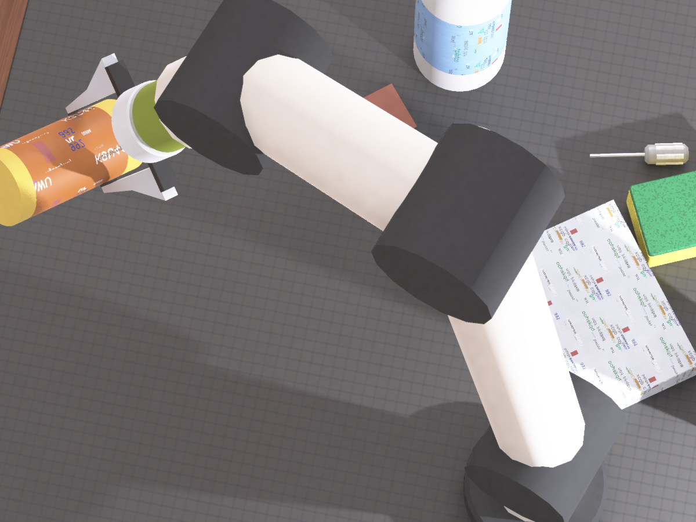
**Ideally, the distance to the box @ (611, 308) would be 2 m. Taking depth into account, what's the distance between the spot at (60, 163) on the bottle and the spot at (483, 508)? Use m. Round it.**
0.5 m.

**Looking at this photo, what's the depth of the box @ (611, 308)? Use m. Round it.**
2.5 m.

